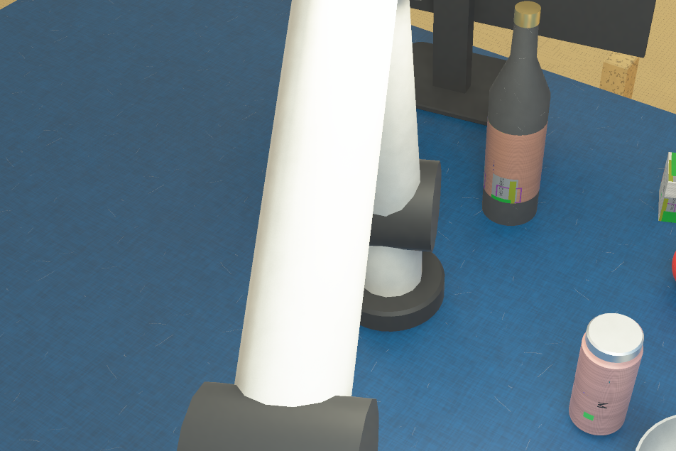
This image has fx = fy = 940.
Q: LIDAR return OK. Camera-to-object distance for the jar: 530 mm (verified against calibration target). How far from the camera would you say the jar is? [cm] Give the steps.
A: Distance ≈ 53.0 cm (given)
There's nothing to calculate: the depth is 53.0 cm.
